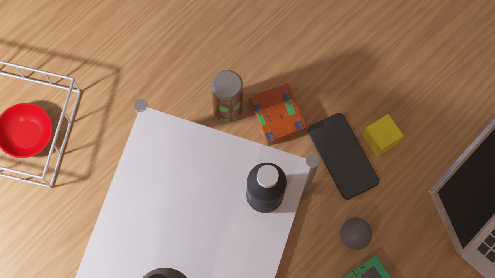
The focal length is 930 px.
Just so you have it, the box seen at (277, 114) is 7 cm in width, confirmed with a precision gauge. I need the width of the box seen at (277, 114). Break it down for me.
Physical size = 7.0 cm (as stated)
Answer: 7.0 cm
